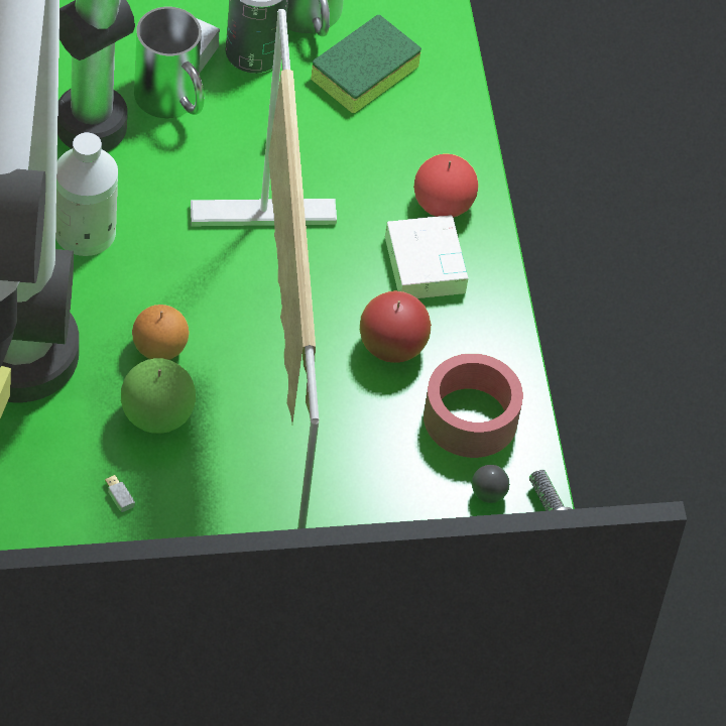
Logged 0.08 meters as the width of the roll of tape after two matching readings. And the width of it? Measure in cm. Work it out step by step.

Physical span ≈ 8.0 cm (as stated)
Answer: 8.0 cm
